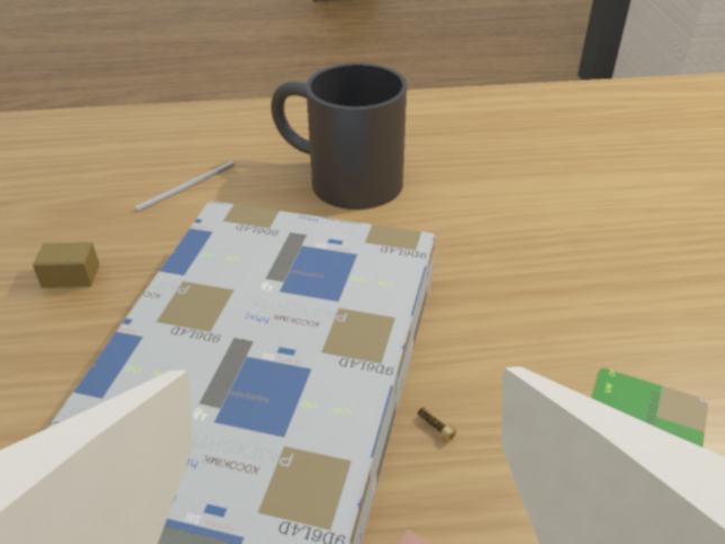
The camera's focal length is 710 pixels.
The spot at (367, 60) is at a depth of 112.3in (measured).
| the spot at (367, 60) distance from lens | 112.3in. |
